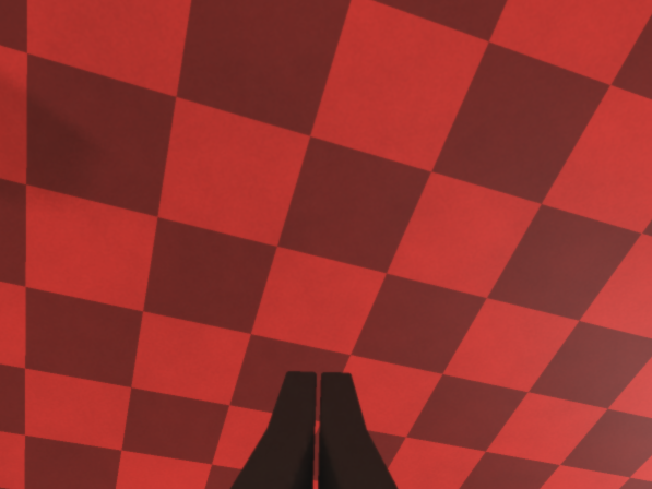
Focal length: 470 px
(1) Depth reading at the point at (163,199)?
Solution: 10.7 centimeters
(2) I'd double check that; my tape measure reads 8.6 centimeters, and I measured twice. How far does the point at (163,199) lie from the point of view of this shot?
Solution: 8.6 centimeters
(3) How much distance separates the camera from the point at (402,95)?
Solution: 7.8 centimeters
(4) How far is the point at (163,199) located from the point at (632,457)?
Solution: 14 centimeters
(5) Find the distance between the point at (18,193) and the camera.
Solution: 8.4 centimeters
